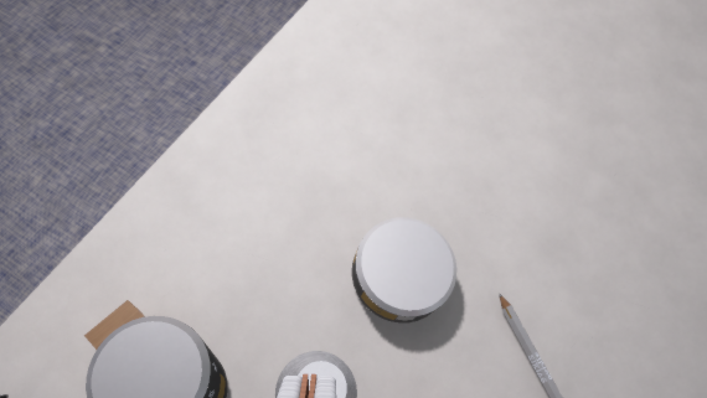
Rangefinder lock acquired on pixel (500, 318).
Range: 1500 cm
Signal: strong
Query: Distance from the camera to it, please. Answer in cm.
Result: About 45.4 cm, going by the photo. Is 1500 cm a typo?
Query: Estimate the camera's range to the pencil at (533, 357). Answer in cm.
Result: 43.4 cm
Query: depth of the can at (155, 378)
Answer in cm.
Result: 28.7 cm
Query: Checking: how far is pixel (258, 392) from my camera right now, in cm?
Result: 40.4 cm
